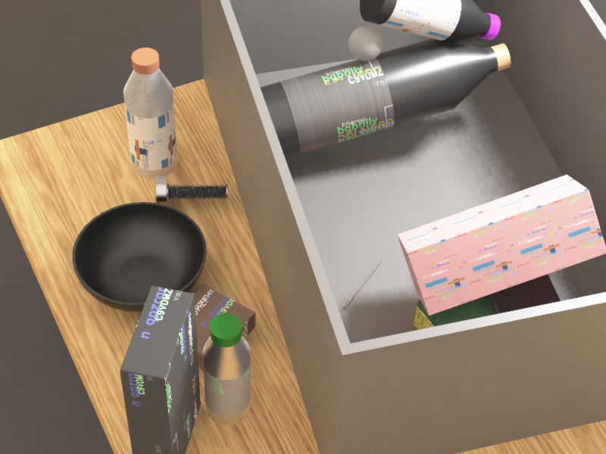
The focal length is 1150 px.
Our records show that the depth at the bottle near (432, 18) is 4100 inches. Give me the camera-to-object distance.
About 51.2 inches, going by the photo. Is 4100 inches a typo?

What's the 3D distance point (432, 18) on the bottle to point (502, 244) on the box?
~11.5 inches

